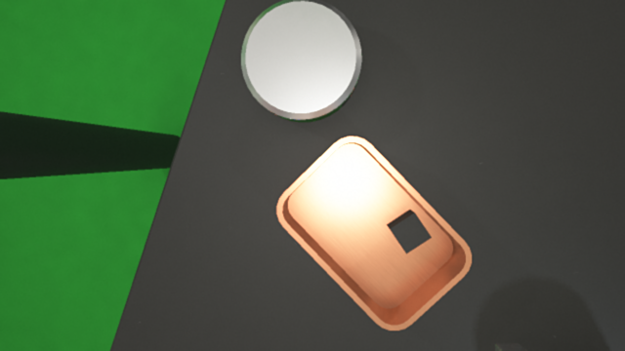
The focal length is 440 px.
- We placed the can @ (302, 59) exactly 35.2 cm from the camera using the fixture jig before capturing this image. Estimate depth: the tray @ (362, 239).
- 39.3 cm
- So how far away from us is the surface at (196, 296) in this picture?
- 40.8 cm
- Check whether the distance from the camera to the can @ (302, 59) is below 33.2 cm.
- no
